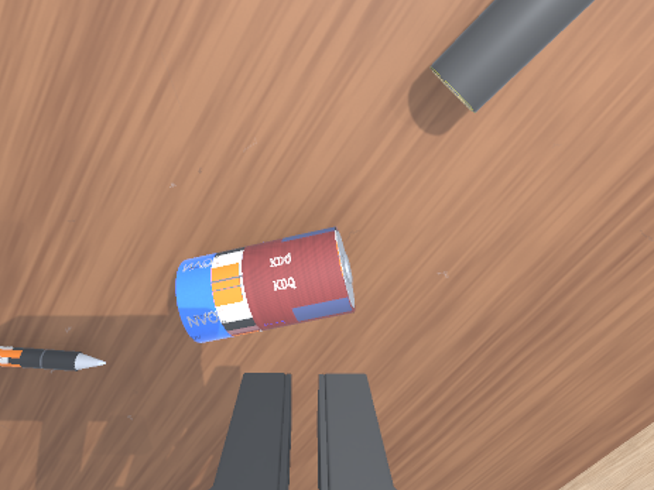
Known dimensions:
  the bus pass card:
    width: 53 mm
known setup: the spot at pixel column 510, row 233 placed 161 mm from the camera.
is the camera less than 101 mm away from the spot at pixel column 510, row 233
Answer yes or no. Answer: no
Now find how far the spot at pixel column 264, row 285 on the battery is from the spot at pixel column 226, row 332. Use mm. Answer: 21 mm
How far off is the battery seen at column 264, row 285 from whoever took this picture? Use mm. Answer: 140 mm
